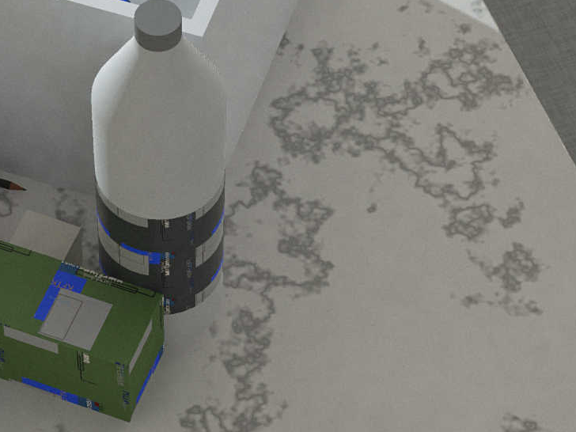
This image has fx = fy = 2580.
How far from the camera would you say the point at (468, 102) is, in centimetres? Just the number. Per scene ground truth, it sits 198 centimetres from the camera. 198
